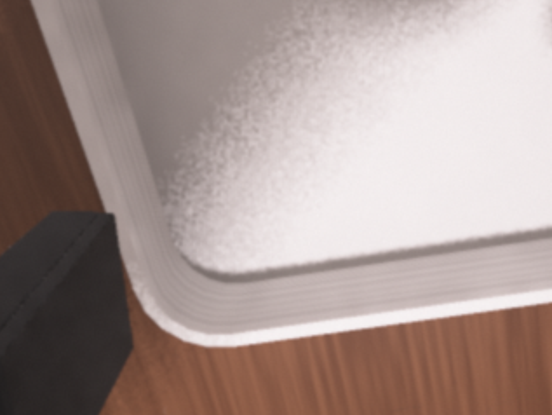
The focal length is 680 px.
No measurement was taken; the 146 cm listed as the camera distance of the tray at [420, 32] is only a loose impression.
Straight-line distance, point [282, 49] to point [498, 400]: 15 cm.
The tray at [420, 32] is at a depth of 19 cm.
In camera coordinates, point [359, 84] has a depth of 20 cm.
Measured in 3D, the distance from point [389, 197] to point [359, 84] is 4 cm.
